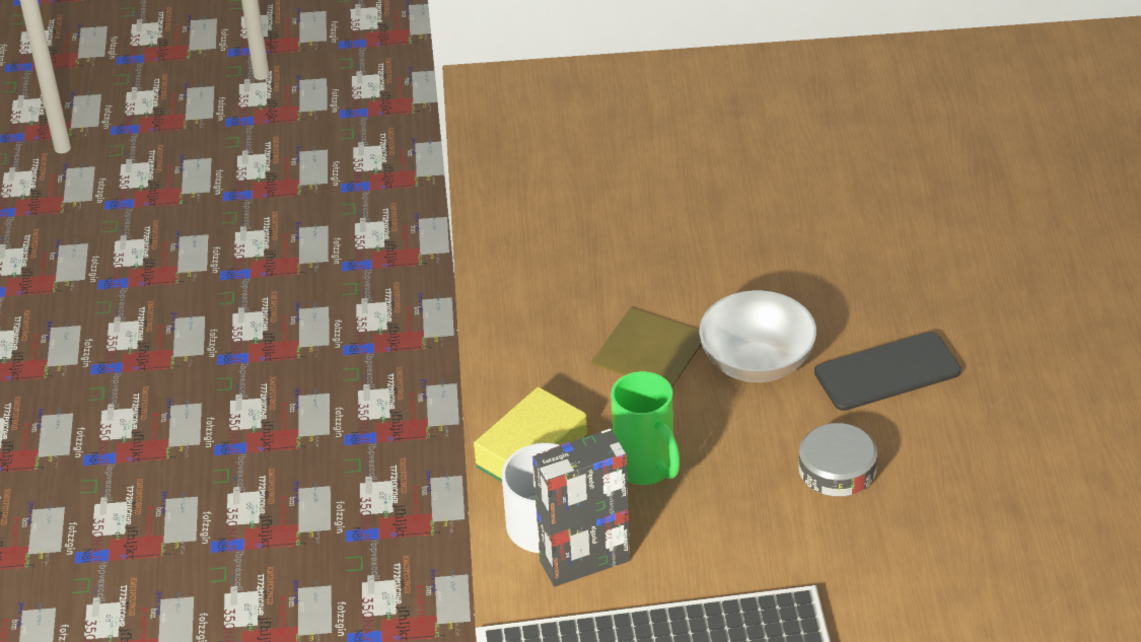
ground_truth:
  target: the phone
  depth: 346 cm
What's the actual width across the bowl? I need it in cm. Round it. 15 cm
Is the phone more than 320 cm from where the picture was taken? yes
